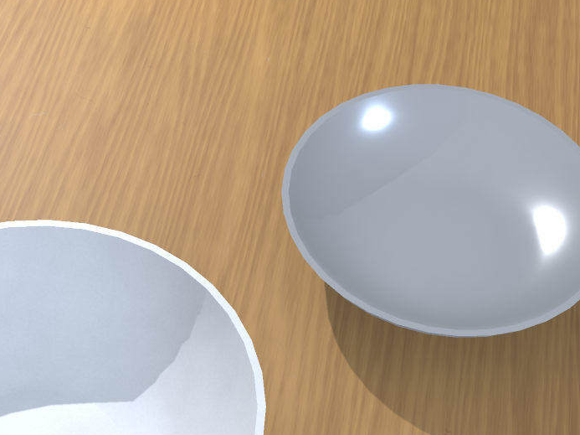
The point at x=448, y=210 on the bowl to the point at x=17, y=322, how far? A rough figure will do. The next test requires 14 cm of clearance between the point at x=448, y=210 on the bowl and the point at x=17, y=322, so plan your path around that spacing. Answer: 19 cm
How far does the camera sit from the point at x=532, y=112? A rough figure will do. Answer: 63 cm
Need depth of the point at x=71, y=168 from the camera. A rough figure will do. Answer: 63 cm
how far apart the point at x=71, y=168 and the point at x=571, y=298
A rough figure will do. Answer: 23 cm
